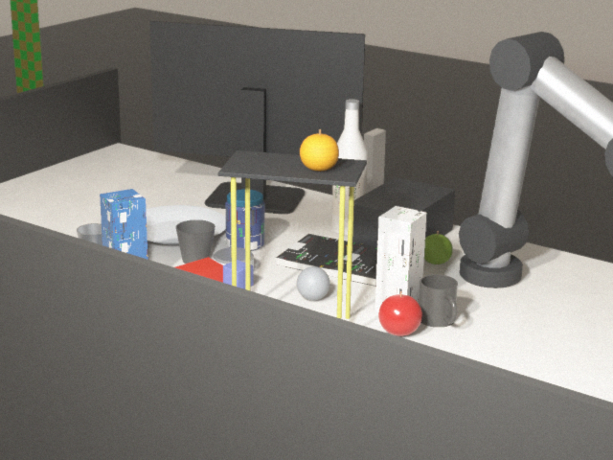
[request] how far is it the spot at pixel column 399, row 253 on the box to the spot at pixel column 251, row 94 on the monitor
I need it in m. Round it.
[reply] ~0.7m
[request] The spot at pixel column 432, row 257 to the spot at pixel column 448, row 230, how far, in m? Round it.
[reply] ~0.2m
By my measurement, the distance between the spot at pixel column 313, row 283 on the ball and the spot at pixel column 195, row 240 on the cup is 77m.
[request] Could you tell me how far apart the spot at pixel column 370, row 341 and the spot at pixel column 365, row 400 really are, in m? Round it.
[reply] ~0.1m
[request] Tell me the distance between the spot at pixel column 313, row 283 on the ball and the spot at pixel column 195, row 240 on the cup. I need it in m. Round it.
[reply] It looks closer to 0.3m, so I'd double-check that 77m.
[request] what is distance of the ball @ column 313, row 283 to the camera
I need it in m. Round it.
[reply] ~2.3m
